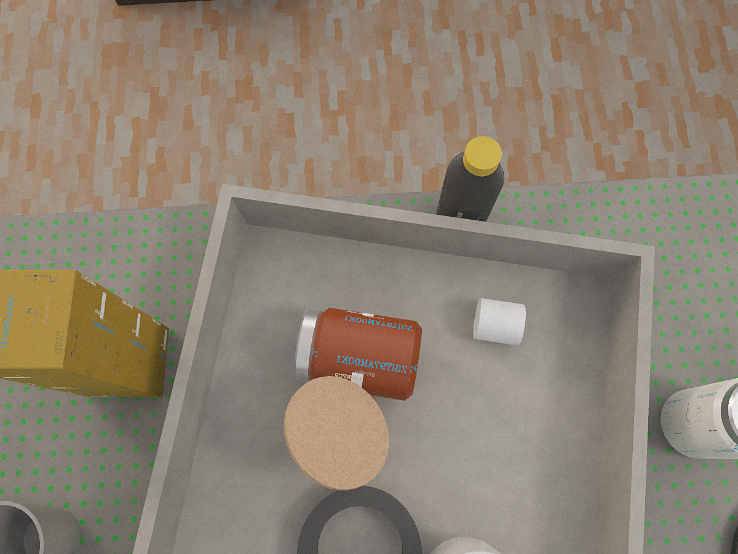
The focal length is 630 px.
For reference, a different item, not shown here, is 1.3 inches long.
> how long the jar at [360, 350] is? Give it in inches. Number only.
4.2
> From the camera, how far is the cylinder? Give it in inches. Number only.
23
